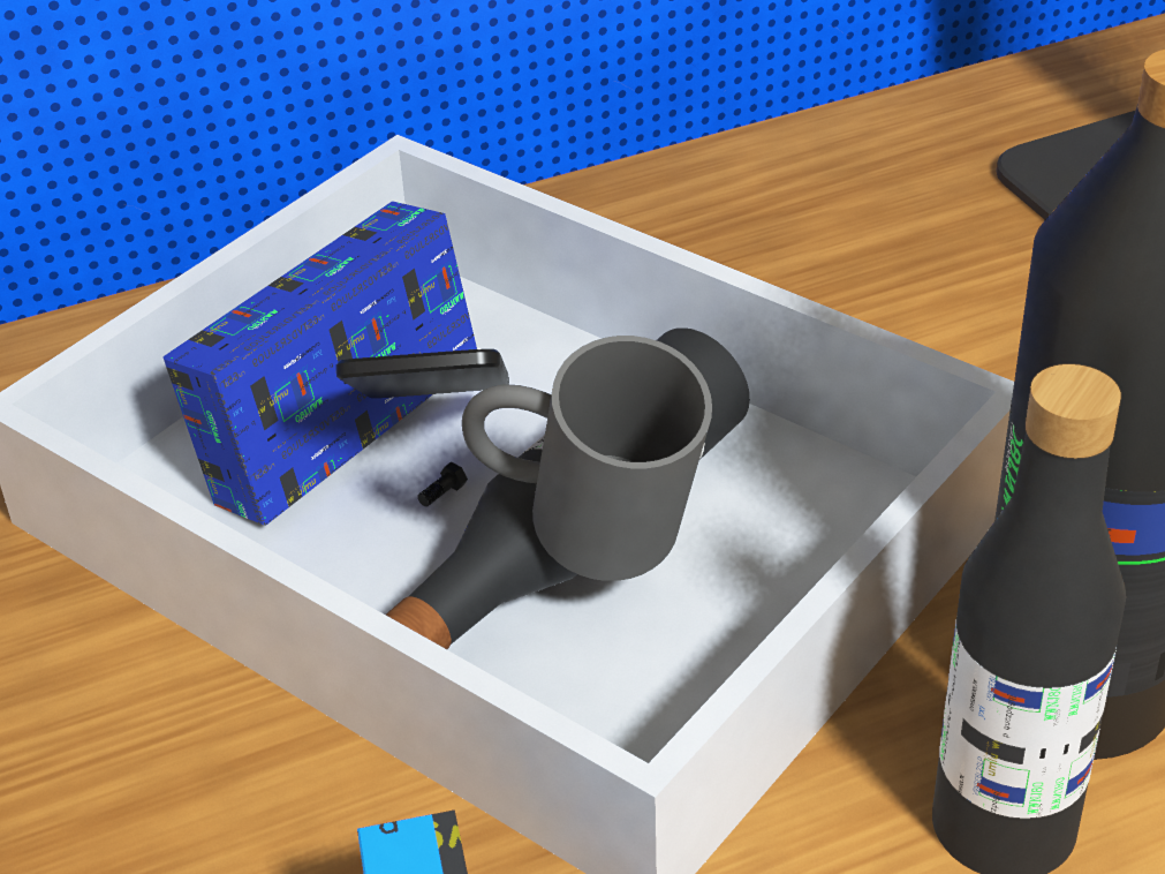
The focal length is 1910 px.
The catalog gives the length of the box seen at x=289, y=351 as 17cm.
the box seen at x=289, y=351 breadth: 9.8cm
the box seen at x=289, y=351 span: 17cm
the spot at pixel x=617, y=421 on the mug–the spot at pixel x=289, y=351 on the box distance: 17.4cm
